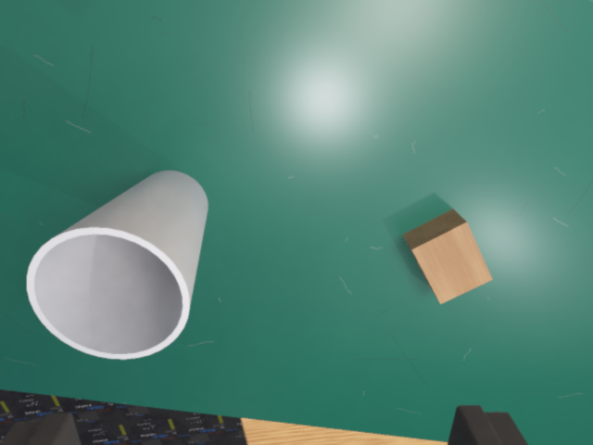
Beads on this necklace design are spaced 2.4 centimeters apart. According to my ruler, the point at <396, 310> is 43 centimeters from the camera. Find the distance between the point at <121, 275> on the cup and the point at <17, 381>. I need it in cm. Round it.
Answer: Approx. 27 centimeters
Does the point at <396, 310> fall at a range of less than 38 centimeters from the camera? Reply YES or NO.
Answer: NO
